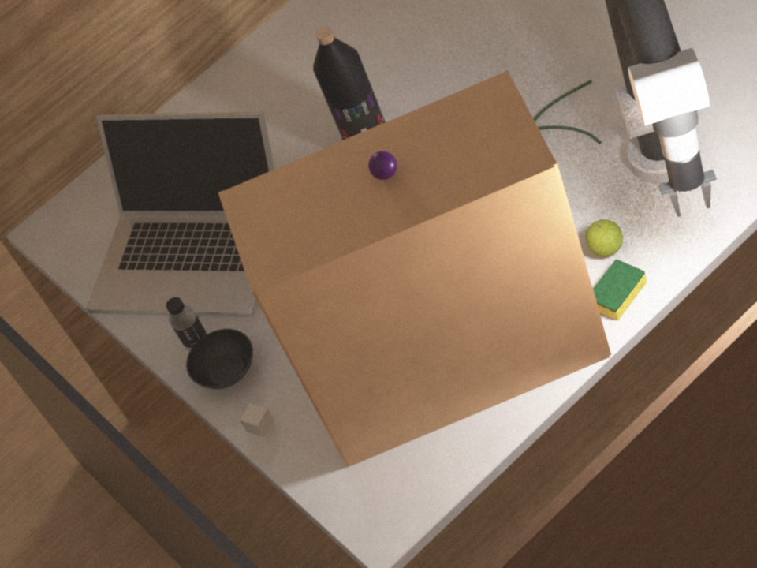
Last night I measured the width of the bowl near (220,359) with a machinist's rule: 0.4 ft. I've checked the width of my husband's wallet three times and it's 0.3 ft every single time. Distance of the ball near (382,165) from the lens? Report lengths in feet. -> Roughly 8.9 ft
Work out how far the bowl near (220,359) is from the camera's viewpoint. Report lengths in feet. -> Roughly 10.9 ft
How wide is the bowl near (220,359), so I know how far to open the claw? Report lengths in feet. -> 0.4 ft
